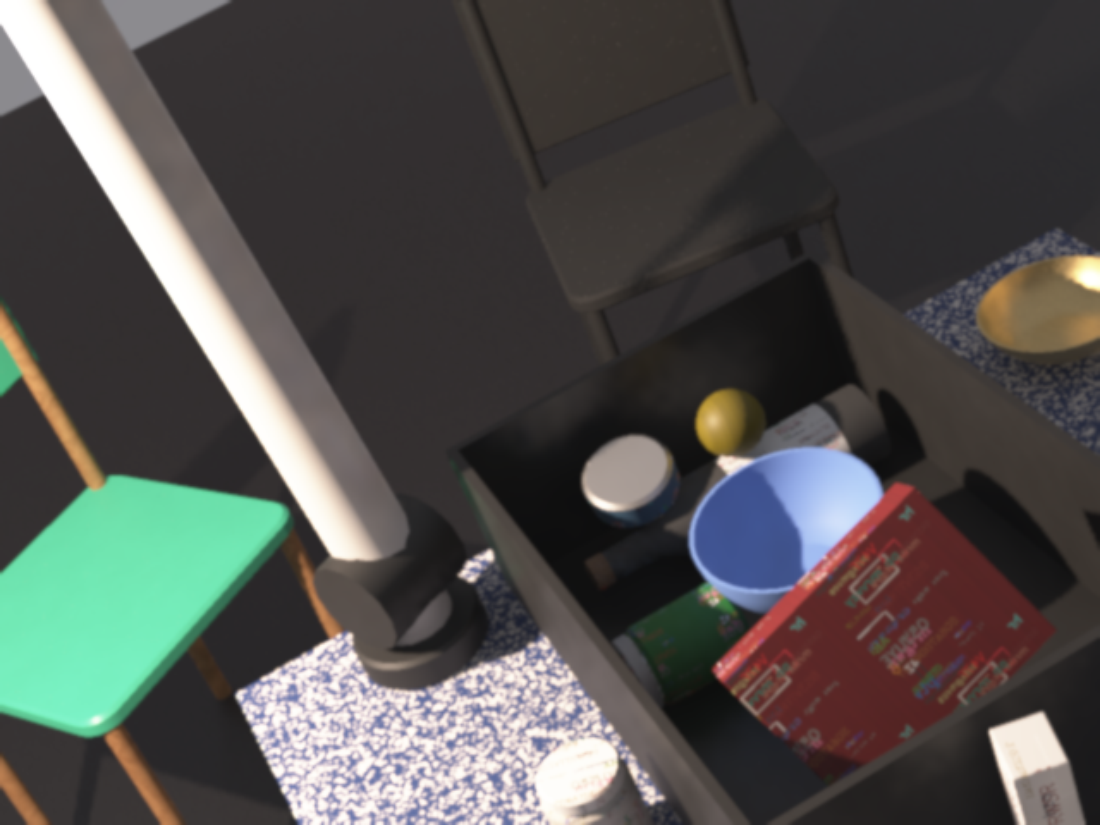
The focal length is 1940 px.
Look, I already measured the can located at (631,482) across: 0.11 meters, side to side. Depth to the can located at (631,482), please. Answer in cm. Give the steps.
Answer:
Real size ≈ 11.0 cm (from the question)
Opposite edges: (590, 502), (673, 460)
Size in the image = √((673 - 590)² + (502 - 460)²) = 93 px
Depth = focal length × real size / size in the image = 1940 × 11.0 / 93 = 229.5 cm
